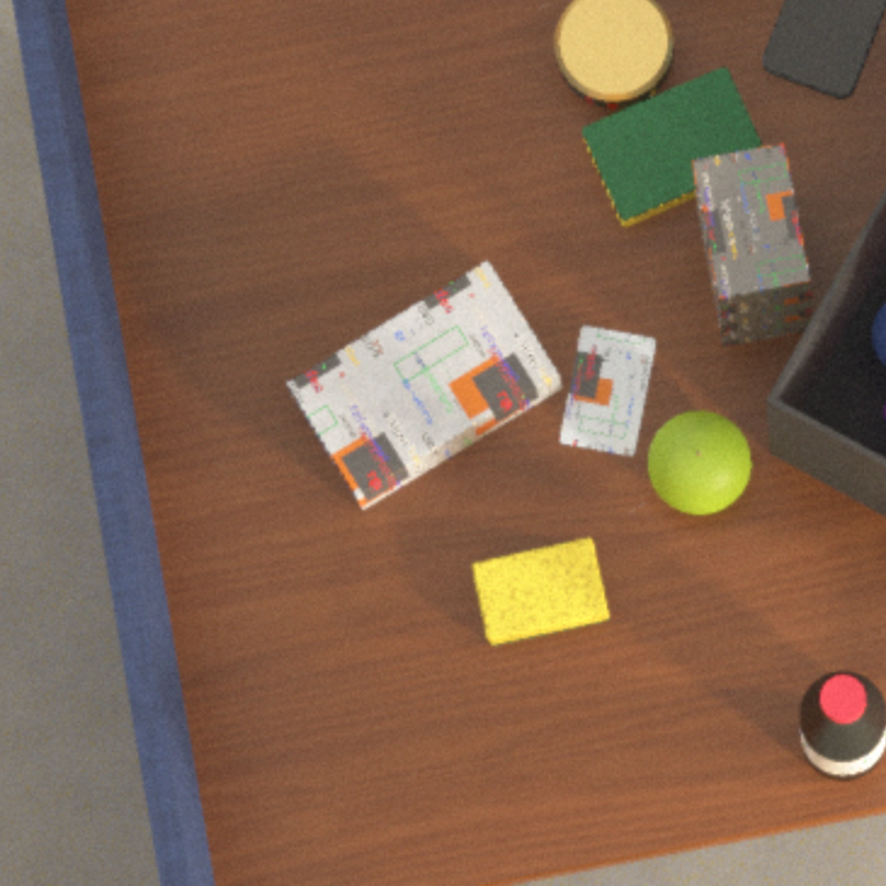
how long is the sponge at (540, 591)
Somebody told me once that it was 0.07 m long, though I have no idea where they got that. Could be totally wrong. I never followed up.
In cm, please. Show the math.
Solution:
Depth ≈ 432.7 cm
Opposite edges: (482, 604), (600, 578)
Size in the image = √((600 - 482)² + (604 - 578)²) = 121 px
Focal length ≈ 6180 px
Physical size = depth · size in the image / focal length = 432.7 · 121 / 6180 = 8.5 cm
